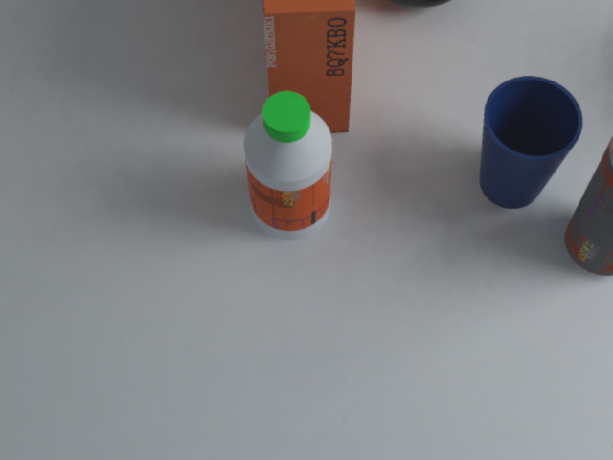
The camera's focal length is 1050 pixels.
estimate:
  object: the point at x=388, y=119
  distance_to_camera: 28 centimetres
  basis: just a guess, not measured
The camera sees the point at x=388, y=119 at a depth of 80 centimetres.
